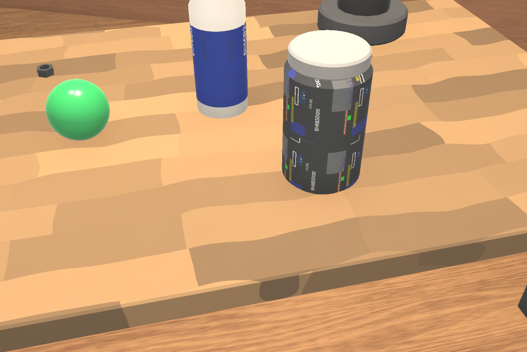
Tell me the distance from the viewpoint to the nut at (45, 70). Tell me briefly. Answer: 70.9 cm, roughly.
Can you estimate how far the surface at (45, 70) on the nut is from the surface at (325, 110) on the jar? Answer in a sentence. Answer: That's roughly 42.8 cm.
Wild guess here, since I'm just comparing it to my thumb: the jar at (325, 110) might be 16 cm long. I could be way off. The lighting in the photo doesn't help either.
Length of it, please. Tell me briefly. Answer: Around 14.9 cm, longest side.
